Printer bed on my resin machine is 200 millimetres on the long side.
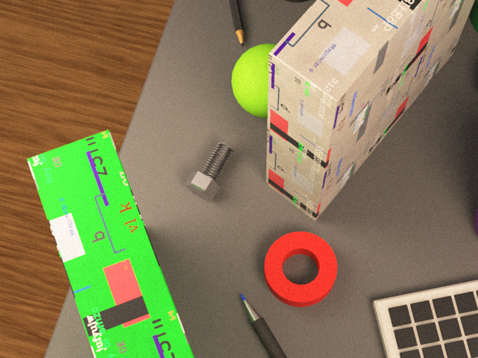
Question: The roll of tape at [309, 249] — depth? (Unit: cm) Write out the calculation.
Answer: Real size ≈ 6.1 cm
Endpoints: (265, 267), (336, 271)
Size in pixels = √((336 - 265)² + (271 - 267)²) = 71 px
Focal length ≈ 990 px
Distance = focal length · real size / size in pixels = 990 · 6.1 / 71 = 85.1 cm
